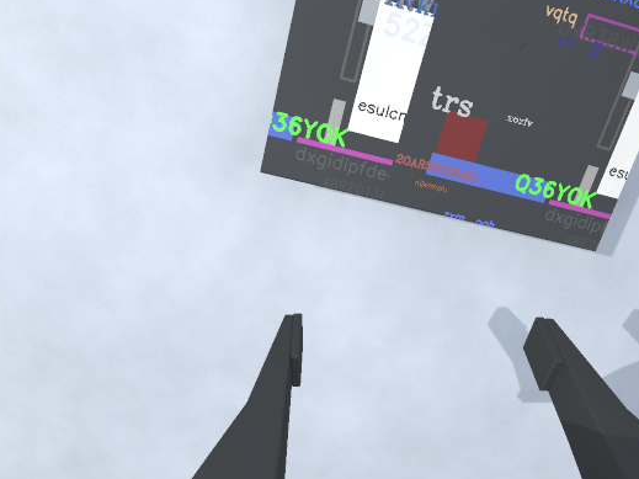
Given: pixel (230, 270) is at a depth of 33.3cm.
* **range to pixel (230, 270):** 33.3cm.
